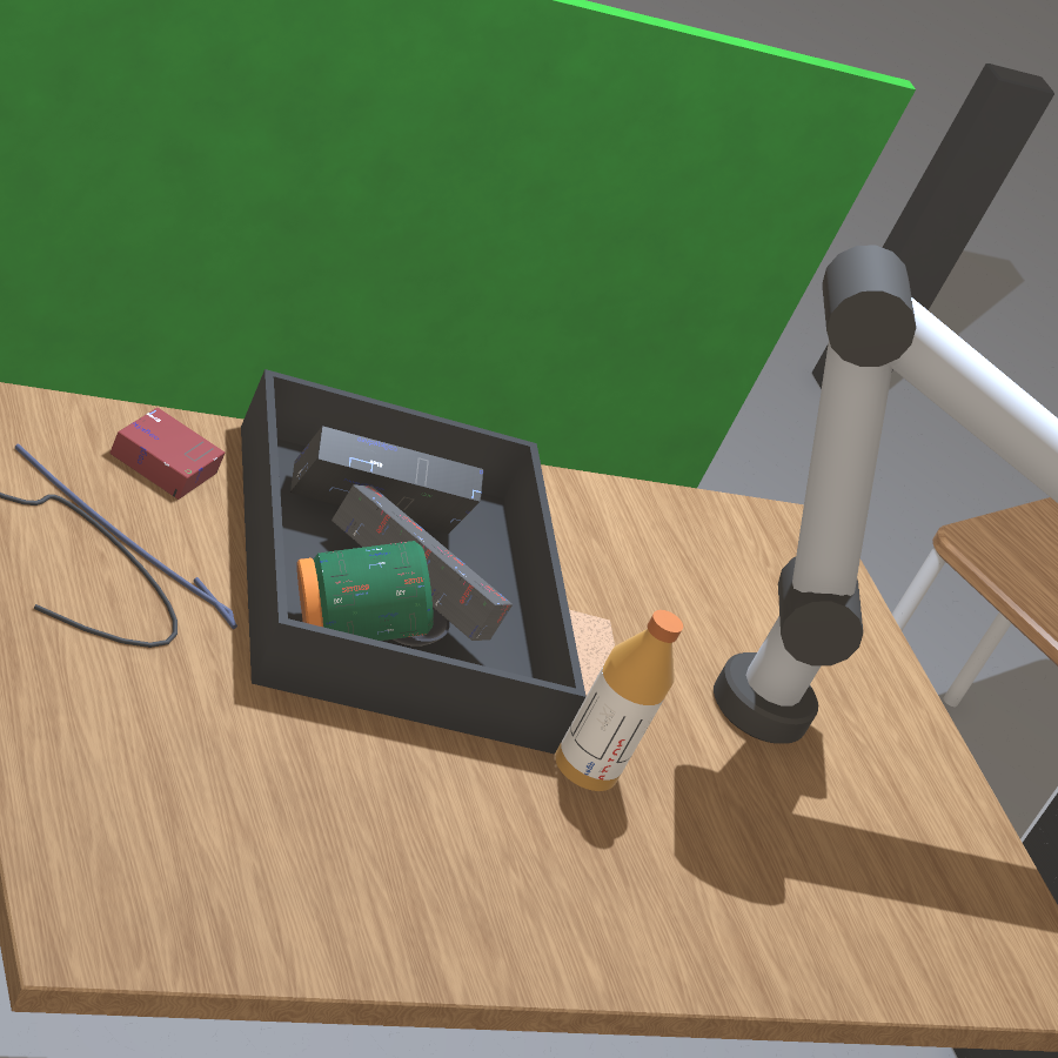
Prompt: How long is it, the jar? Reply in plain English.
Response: Along its longest axis, the jar measures 12 cm.

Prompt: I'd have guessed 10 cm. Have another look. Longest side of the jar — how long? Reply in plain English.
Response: The true length of the jar, not its pixel size, is 12 cm.

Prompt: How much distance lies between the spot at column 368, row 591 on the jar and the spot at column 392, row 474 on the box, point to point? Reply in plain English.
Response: The spot at column 368, row 591 on the jar and the spot at column 392, row 474 on the box are 22 cm apart.

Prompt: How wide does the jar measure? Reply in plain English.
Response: The width across the jar works out to 8 cm.

